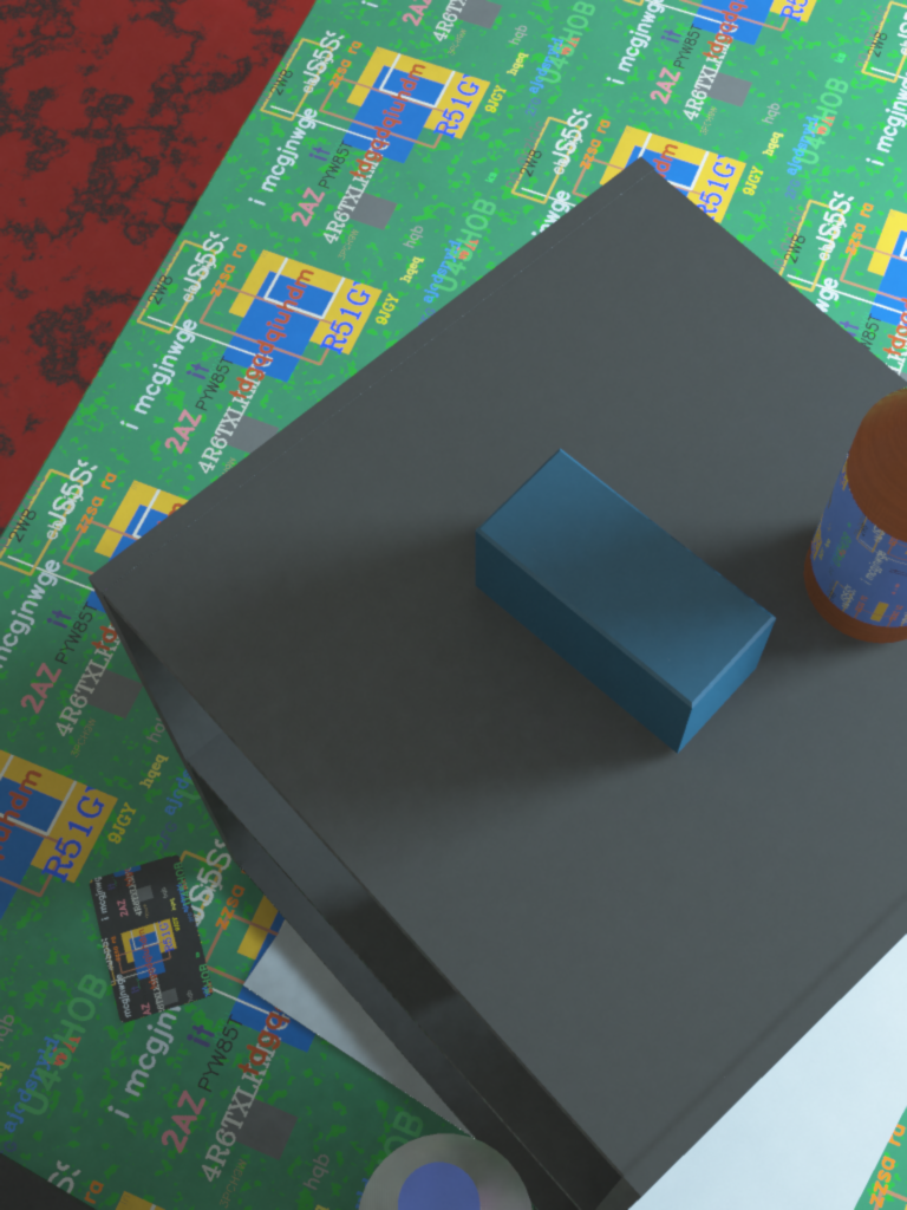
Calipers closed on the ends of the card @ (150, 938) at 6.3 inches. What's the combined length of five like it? 31.5 inches.
